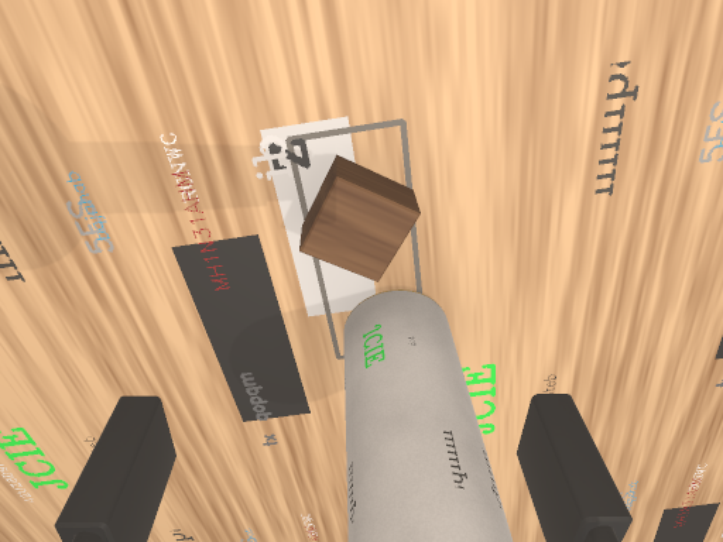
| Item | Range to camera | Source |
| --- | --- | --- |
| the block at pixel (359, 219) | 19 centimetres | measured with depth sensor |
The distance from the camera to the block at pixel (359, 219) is 19 centimetres.
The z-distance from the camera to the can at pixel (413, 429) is 17 centimetres.
